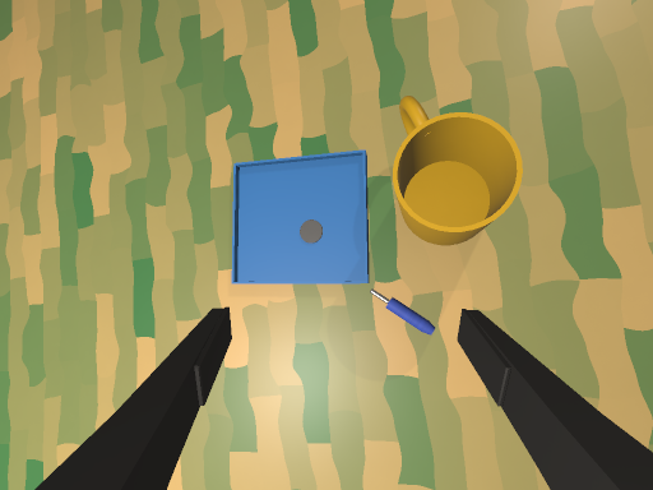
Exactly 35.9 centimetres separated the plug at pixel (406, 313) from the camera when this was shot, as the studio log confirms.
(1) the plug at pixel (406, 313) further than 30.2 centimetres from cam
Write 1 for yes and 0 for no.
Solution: 1
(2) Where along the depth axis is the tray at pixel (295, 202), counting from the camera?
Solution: About 41.3 centimetres.
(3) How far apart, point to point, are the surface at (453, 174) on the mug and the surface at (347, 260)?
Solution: About 14.5 centimetres.
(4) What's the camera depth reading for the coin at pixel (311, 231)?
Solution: About 40.1 centimetres.
